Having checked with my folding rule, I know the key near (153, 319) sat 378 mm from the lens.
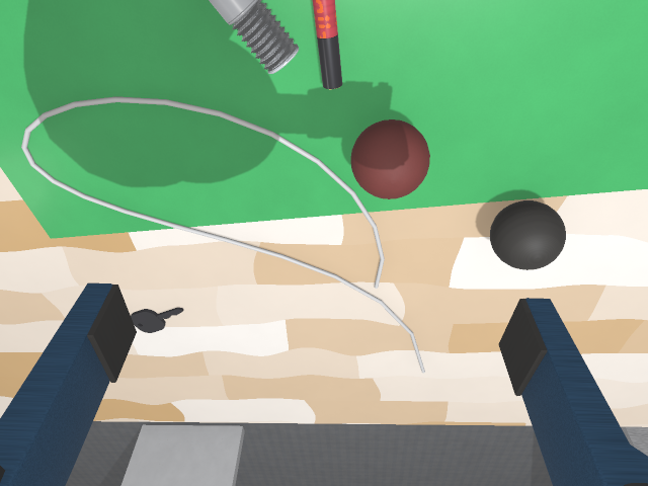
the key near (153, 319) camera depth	378 mm
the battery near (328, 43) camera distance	218 mm
